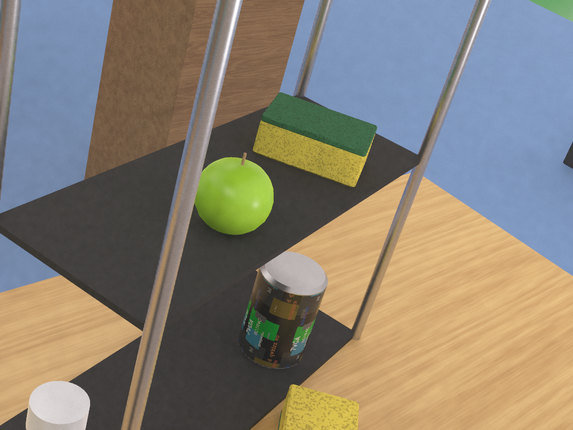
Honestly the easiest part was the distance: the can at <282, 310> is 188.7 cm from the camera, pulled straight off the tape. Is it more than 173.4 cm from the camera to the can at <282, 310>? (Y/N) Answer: Y.
